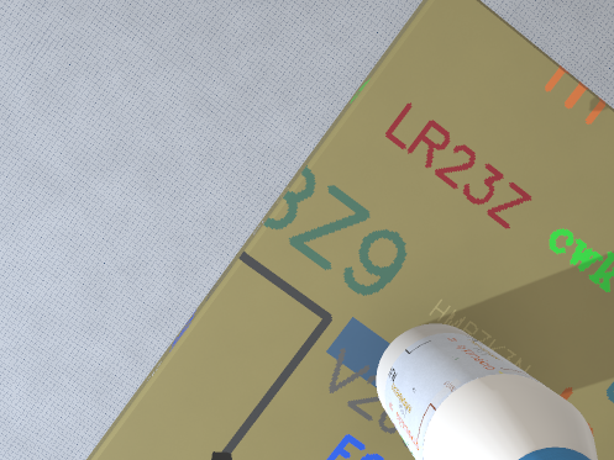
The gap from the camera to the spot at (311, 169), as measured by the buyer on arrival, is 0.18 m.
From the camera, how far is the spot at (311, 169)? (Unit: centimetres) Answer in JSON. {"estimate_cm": 18}
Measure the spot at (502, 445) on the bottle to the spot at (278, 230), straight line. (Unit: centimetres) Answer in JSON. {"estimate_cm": 9.1}
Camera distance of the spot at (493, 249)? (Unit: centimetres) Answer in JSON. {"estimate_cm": 18.9}
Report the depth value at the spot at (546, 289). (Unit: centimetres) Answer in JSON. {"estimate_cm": 19.2}
